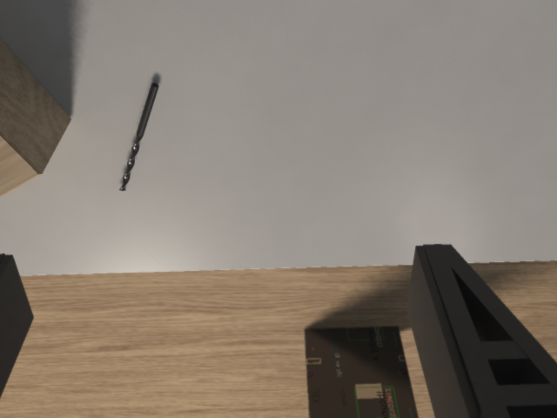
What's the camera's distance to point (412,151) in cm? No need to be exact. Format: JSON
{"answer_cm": 26}
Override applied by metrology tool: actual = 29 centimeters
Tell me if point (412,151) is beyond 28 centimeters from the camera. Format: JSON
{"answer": true}
